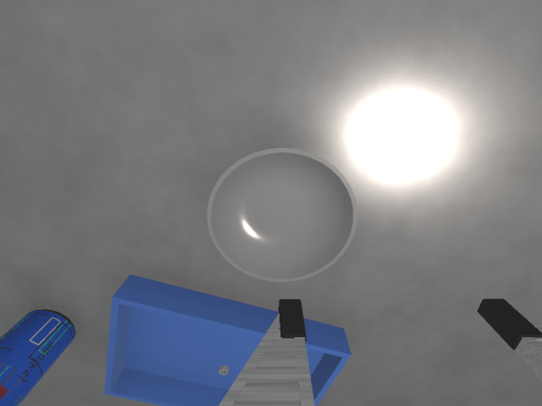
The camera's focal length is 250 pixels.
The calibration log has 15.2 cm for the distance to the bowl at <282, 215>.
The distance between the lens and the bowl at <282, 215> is 15.2 cm.
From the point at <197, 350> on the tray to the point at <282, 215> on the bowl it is 14.3 cm.
